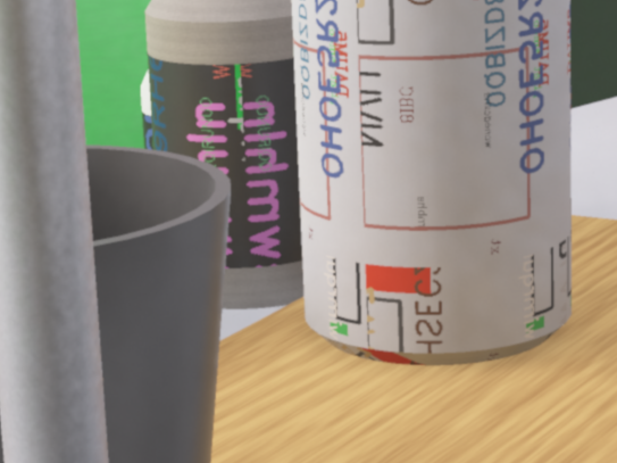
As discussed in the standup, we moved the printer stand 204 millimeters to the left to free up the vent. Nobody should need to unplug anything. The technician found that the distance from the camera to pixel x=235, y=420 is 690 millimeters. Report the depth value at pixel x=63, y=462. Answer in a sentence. It's 347 millimeters away.
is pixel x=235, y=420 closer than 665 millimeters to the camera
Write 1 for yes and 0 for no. 0
